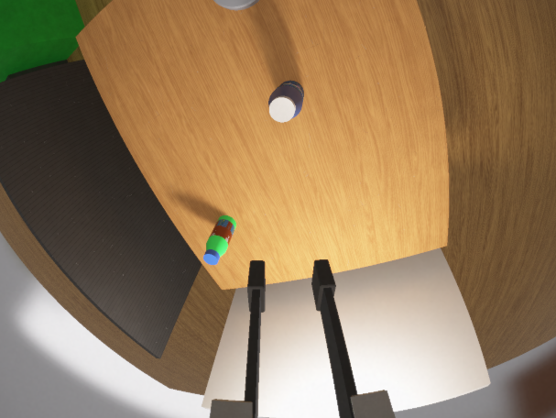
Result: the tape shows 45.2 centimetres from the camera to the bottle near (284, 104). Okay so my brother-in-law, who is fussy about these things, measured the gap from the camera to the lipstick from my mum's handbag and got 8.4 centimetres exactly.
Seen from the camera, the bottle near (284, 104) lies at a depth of 45.2 centimetres.
